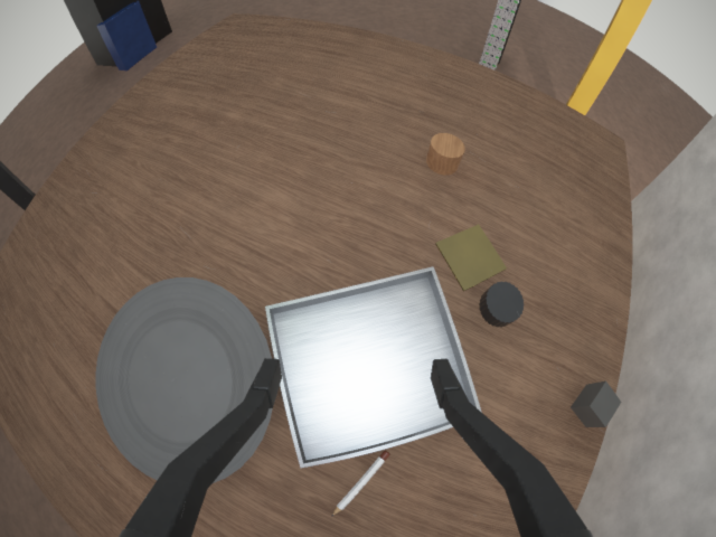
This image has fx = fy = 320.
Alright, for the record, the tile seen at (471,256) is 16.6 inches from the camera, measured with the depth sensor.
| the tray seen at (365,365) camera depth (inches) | 14.4 |
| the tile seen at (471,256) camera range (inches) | 16.6 |
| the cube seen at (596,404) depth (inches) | 11.9 |
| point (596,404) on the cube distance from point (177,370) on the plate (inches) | 20.9 |
